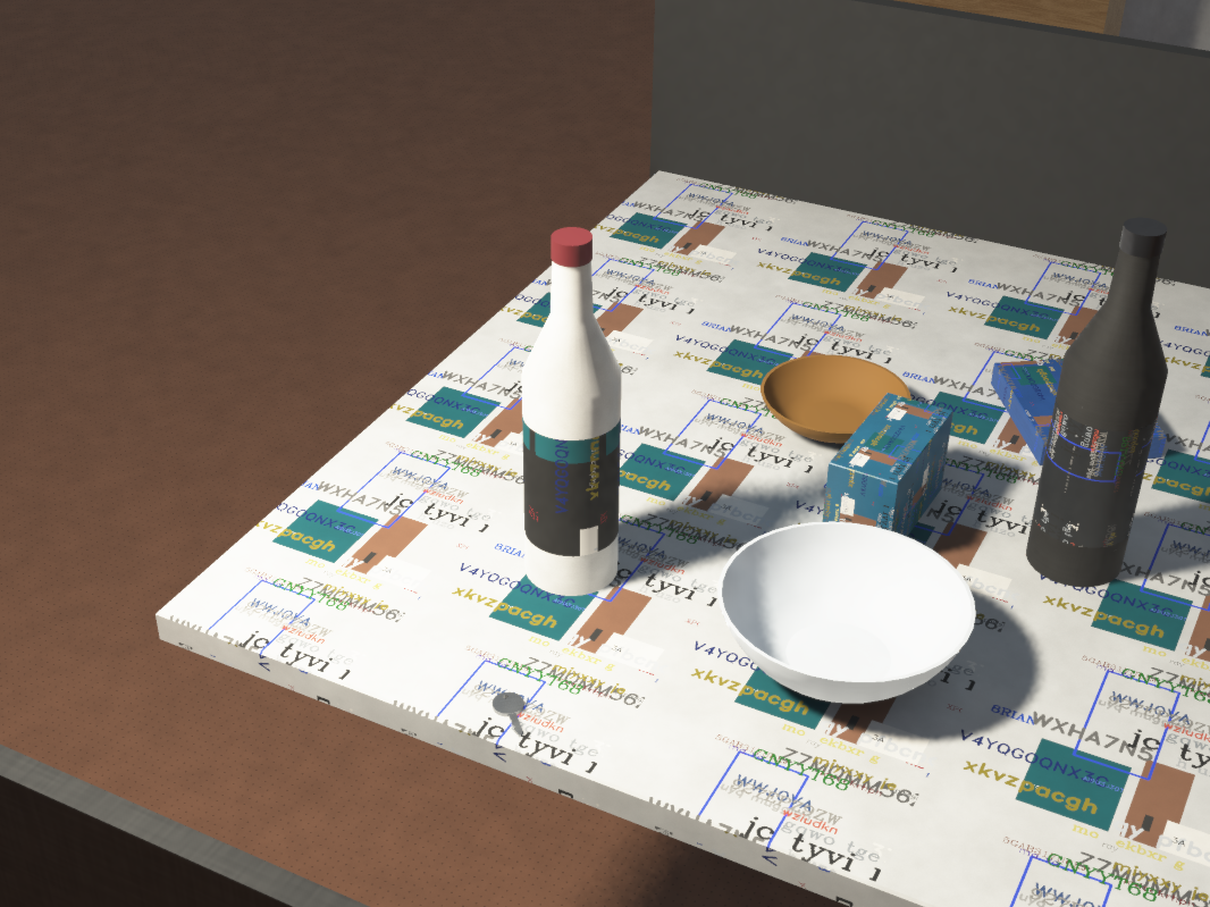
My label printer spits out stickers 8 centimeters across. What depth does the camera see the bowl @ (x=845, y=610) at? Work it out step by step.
Physical size ≈ 18.5 cm
Opposite edges: (723, 612), (975, 612)
Apparent size = 975 - 723 = 252 px
Focal length ≈ 1700 px
Distance from the camera = focal length · physical size / apparent size = 1700 · 18.5 / 252 = 124.8 cm
